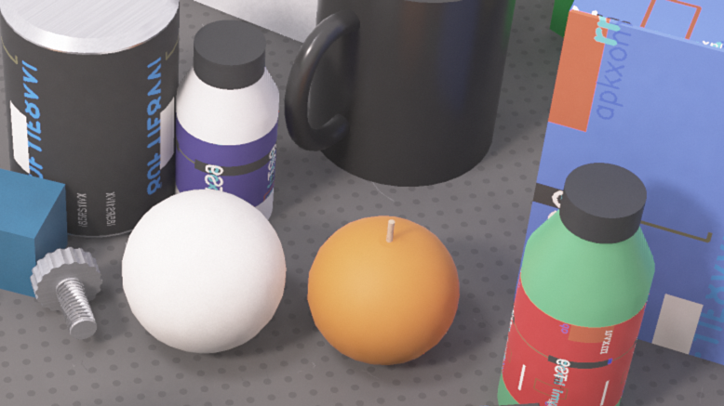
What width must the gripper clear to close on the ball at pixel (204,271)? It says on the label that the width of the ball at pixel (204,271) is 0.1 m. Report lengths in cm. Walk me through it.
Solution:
True size ≈ 10.0 cm (given)
There's nothing to calculate: the width is 10.0 cm.
